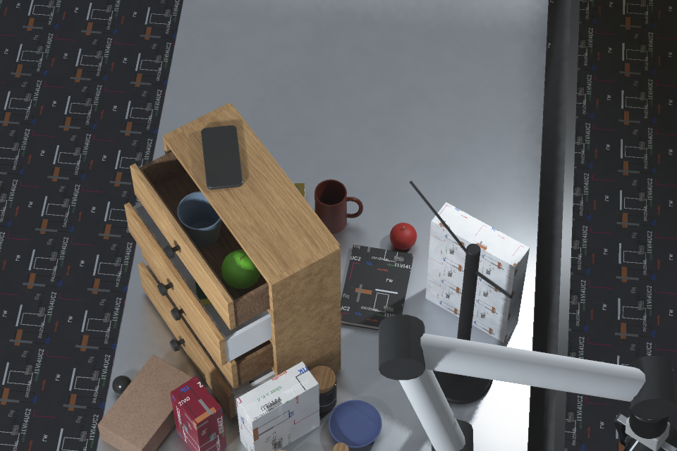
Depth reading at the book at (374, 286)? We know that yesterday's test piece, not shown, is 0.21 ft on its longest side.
Roughly 12.8 ft
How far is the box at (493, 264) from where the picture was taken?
Roughly 11.9 ft
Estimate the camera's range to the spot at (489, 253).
Roughly 11.8 ft
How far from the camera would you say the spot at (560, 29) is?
Roughly 14.2 ft
